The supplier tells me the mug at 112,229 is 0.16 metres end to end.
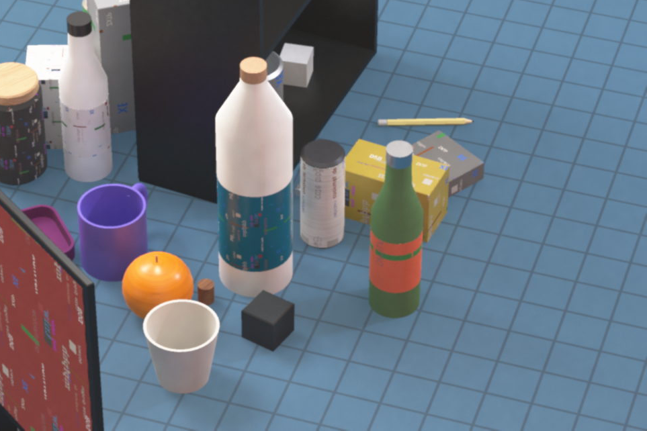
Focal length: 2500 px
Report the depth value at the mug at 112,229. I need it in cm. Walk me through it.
Actual span = 16.0 cm, as given
Endpoints: (112, 184), (113, 281)
Apparent span = √((113 − 112)² + (281 − 184)²) = 97 px
Distance from the camera = focal length × actual span ÷ apparent span = 2500 × 16.0 ÷ 97 = 412.4 cm
